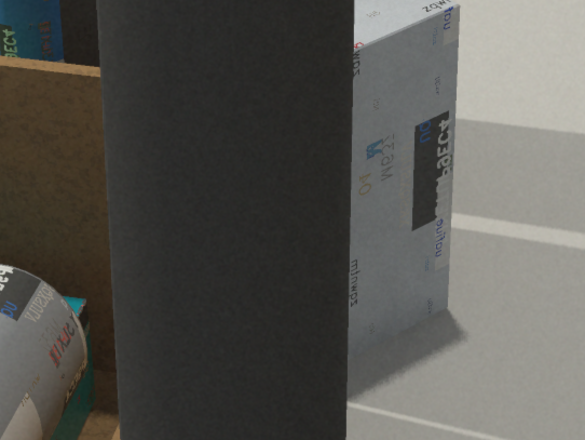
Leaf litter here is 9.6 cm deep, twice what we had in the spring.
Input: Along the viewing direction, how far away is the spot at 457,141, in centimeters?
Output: 120.3 cm
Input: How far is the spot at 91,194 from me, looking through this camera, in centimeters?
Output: 97.8 cm
